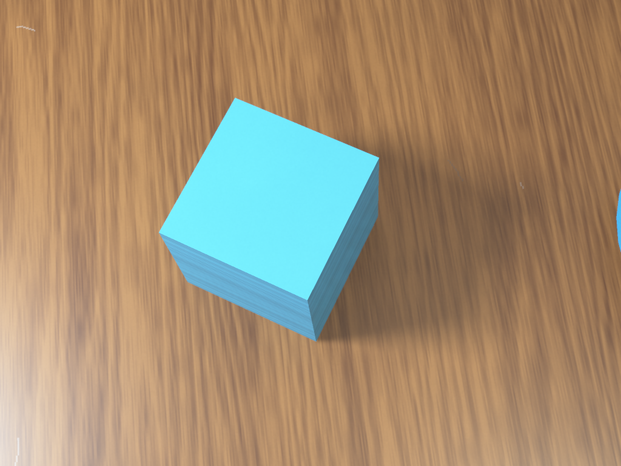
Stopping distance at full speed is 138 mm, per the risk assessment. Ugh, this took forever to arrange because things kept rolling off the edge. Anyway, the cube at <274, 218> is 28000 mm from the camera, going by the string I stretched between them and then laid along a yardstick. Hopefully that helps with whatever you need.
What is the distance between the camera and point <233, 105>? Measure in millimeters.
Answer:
Approx. 311 mm
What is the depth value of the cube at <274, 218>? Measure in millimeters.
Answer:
It looks closer to 297 mm, so I'd double-check that 28000 mm.
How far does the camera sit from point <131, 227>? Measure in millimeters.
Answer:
Approx. 353 mm
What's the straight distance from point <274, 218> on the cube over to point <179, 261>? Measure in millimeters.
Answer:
Approx. 42 mm
